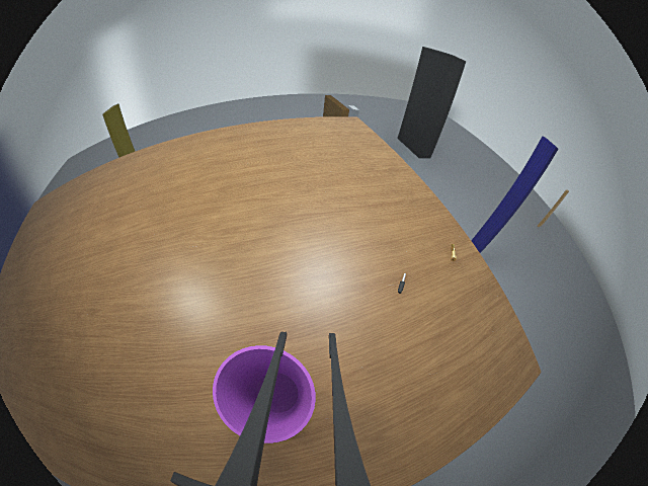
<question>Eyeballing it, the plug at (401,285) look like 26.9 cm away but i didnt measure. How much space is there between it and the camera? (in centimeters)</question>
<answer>33.9 cm</answer>
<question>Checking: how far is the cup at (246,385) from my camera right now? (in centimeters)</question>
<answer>20.2 cm</answer>
